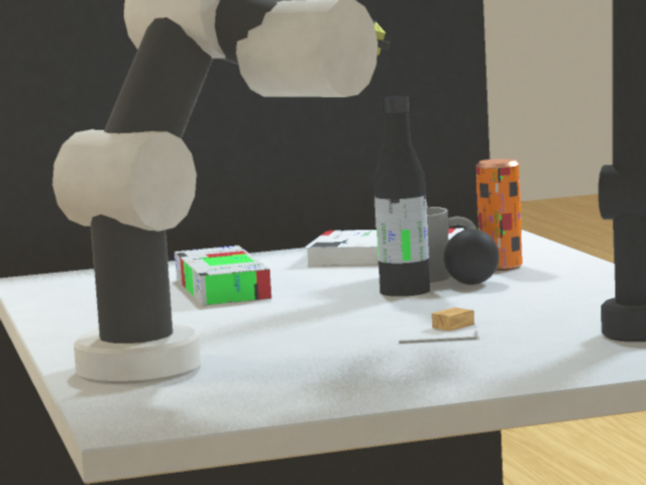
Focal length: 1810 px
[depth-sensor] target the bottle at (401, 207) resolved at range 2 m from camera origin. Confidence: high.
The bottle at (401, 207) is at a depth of 2 m.
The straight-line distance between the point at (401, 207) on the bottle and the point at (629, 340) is 0.36 m.
